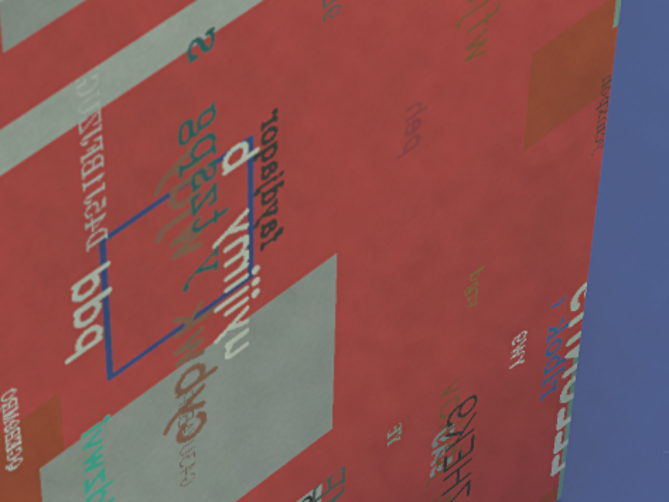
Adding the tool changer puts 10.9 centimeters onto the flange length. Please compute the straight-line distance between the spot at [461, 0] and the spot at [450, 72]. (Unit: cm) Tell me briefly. Looks like 1.3 cm.
